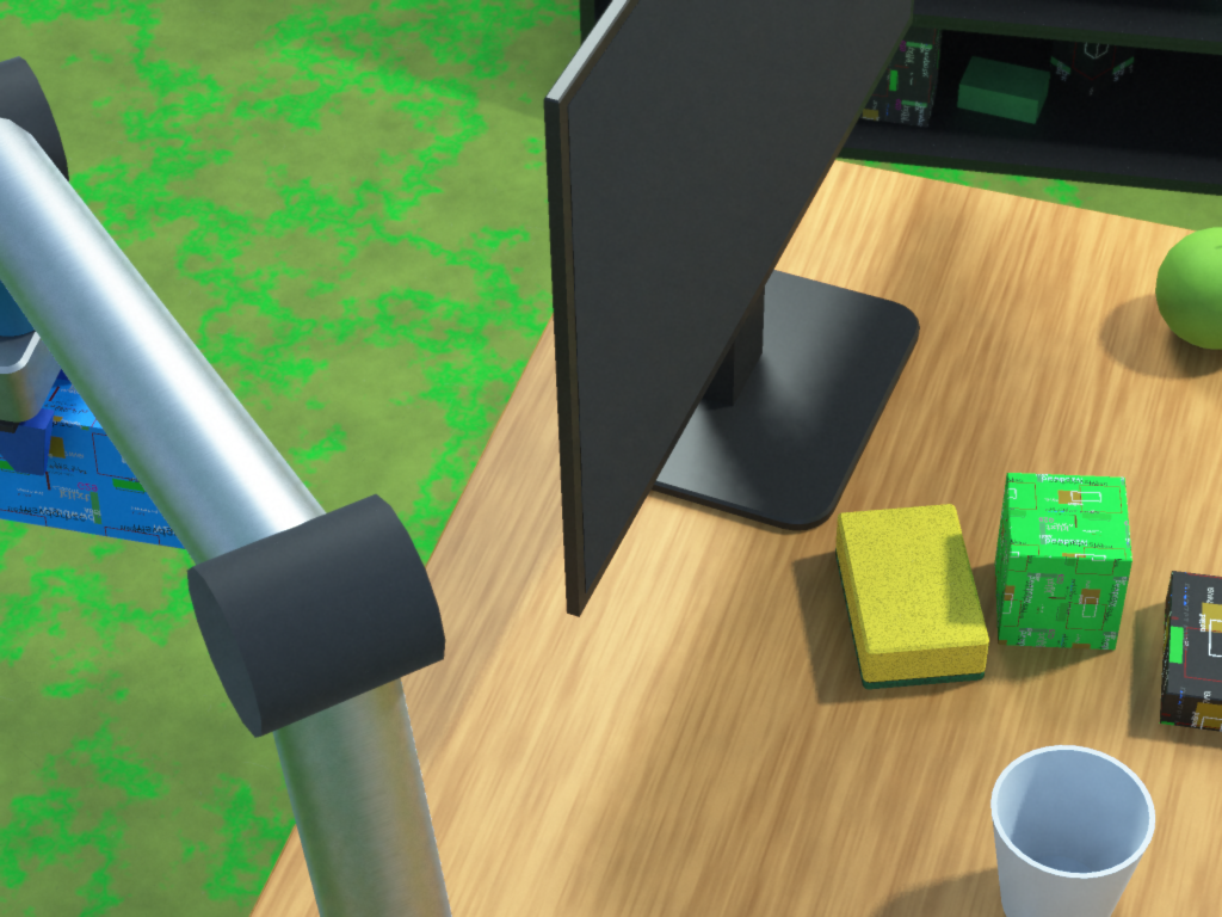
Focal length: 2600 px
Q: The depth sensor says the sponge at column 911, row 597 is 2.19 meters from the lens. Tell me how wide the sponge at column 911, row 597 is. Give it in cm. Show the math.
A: Distance from the camera ≈ 219.0 cm, as given
Opposite edges: (848, 609), (974, 583)
Apparent size = √((974 - 848)² + (609 - 583)²) = 129 px
Actual size = distance from the camera × apparent size / focal length = 219.0 × 129 / 2600 = 10.9 cm
